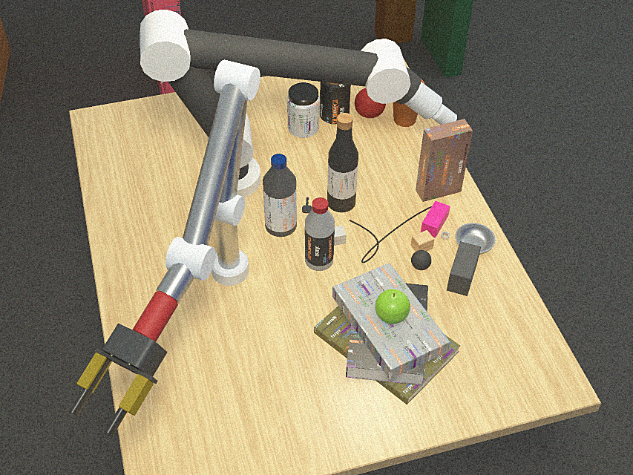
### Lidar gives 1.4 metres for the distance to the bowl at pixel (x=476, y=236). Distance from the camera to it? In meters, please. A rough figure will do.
1.4 metres.

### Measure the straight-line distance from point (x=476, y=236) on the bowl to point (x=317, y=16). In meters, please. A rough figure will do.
About 1.5 metres.

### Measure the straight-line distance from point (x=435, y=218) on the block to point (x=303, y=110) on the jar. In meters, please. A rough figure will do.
About 0.3 metres.

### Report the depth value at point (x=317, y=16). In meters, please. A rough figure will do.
About 2.7 metres.

